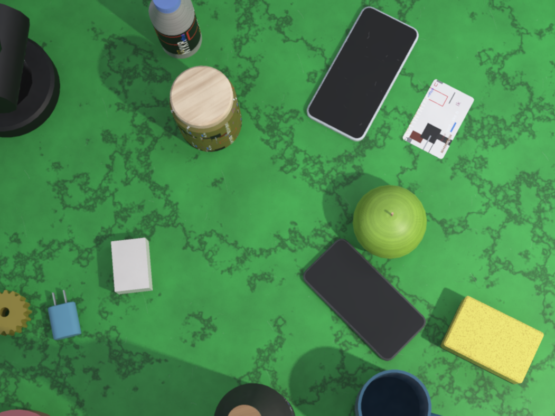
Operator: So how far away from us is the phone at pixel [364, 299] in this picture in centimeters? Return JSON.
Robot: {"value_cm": 122}
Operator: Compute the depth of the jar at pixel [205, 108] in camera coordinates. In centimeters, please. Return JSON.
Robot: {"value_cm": 117}
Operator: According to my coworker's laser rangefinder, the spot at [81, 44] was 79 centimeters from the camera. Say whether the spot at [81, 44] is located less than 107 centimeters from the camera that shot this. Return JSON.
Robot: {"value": true}
